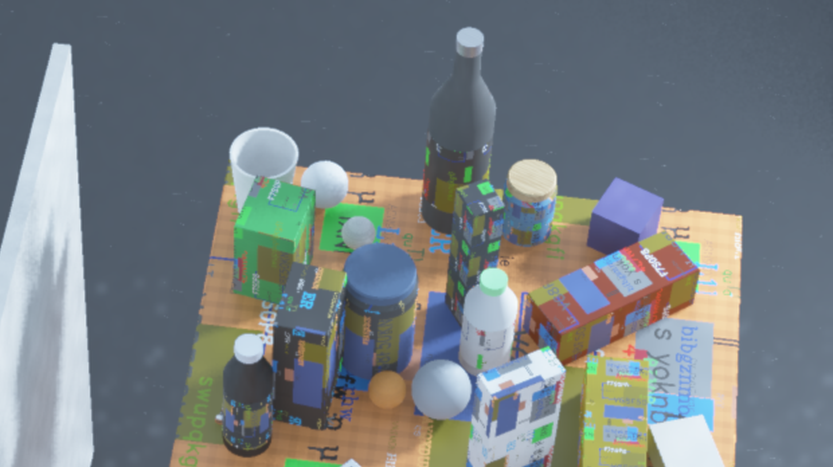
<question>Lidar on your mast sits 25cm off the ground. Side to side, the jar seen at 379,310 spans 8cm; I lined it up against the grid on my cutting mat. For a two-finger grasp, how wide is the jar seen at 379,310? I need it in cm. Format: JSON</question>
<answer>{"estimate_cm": 8}</answer>
